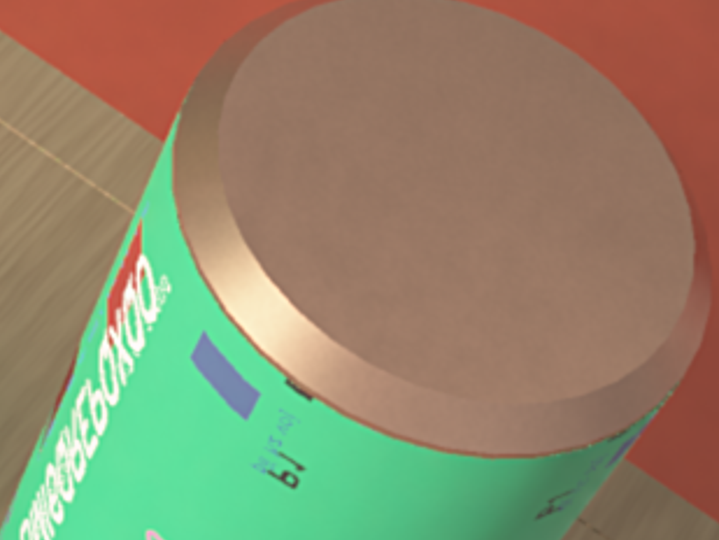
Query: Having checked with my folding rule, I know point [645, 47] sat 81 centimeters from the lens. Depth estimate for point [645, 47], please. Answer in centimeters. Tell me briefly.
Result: The answer is 81cm.
